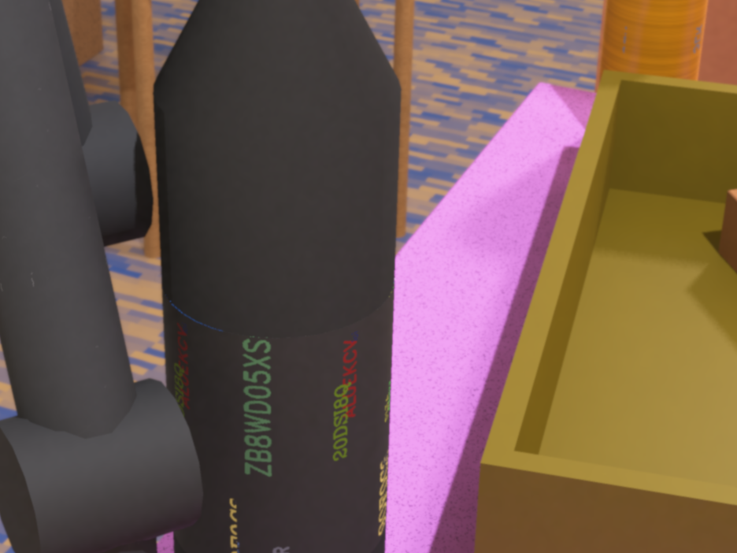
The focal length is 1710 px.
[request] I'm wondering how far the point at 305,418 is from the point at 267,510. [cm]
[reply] 4.4 centimetres.
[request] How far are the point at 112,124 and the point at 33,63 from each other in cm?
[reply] 7.5 centimetres.
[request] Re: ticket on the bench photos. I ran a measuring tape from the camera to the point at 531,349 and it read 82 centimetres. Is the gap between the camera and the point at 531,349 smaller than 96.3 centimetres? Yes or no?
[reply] Yes.
